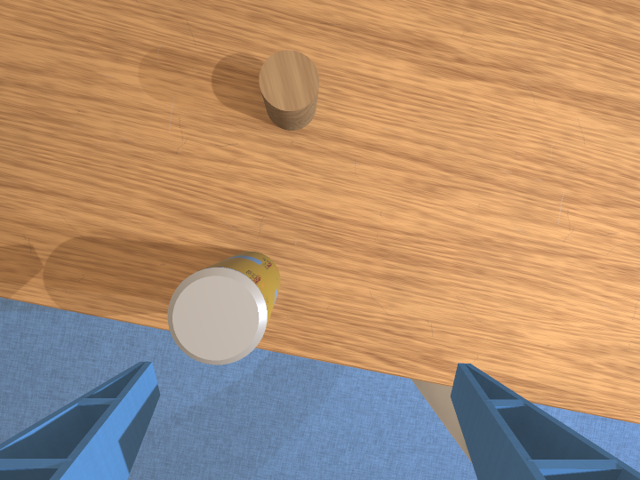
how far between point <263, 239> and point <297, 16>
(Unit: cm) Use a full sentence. Going straight from point <263, 239> to point <297, 16> covers 20.1 cm.
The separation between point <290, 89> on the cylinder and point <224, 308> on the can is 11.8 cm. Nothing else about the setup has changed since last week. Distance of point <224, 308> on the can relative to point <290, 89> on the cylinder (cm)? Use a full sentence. The direct distance between point <290, 89> on the cylinder and point <224, 308> on the can works out to 11.8 cm.
